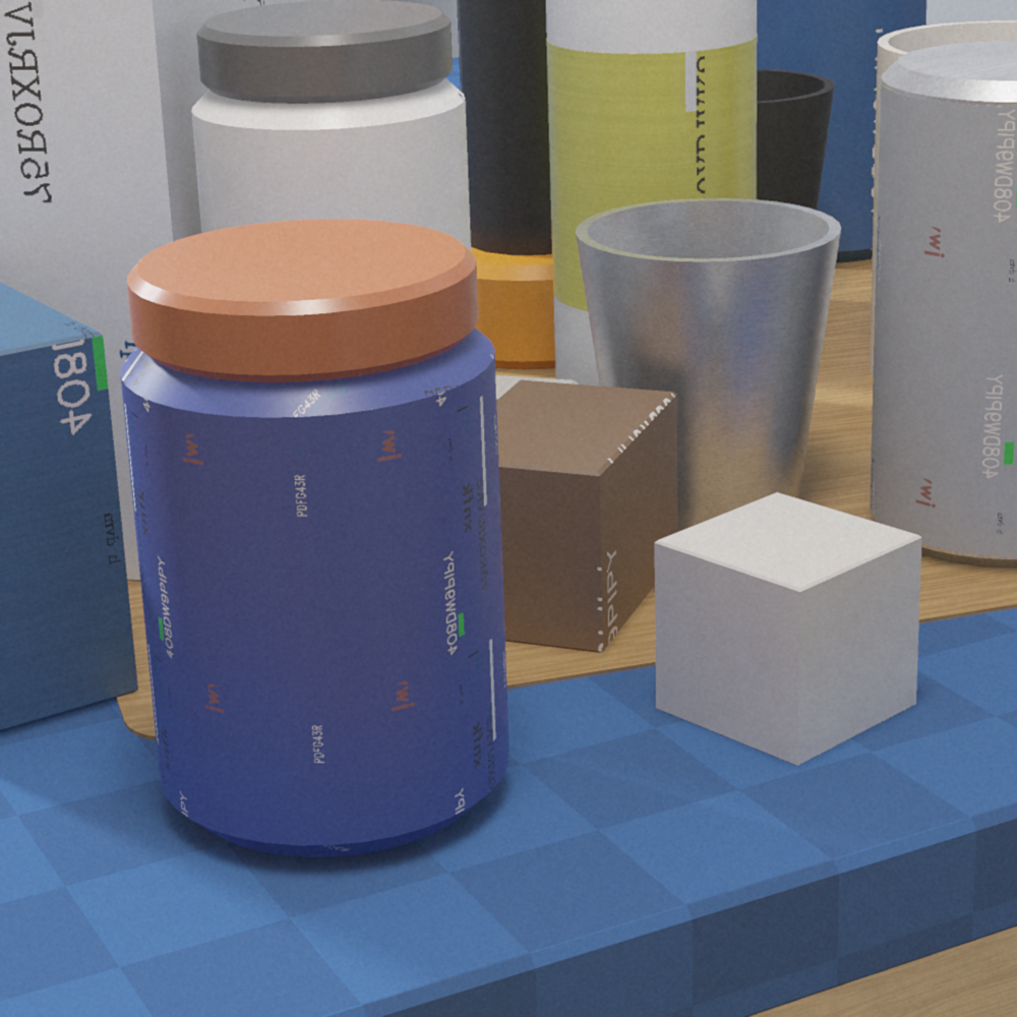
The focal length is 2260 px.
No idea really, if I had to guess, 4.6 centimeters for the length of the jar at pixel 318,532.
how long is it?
12.7 centimeters
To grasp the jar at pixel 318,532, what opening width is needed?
7 centimeters
